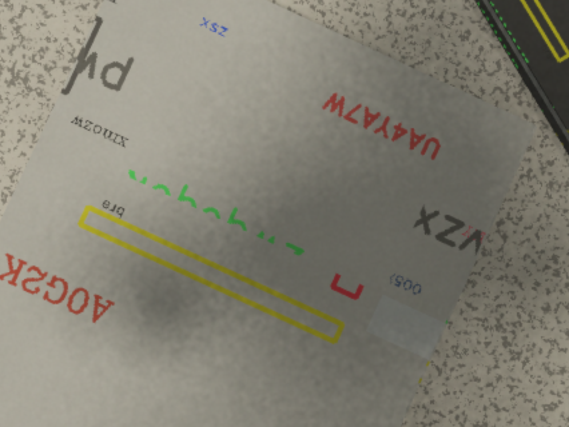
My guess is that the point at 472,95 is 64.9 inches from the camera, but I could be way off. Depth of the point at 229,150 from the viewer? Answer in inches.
approximately 9.8 inches
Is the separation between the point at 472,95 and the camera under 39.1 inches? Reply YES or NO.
YES
